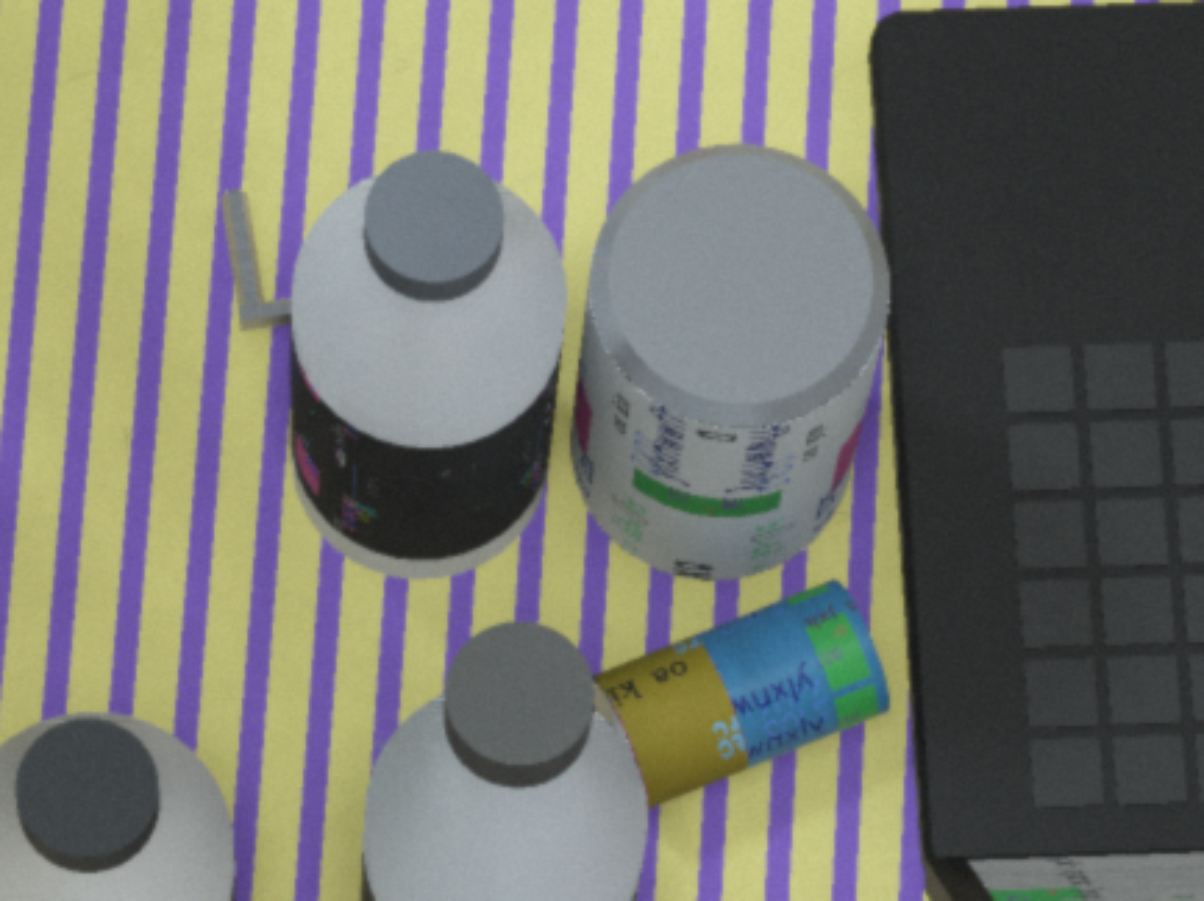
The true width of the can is 0.06 meters.
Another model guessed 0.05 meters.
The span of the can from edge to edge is 0.06 meters.
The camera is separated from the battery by 1.73 meters.
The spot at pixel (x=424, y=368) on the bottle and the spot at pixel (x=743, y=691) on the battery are 0.13 meters apart.
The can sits 1.66 meters from the camera.
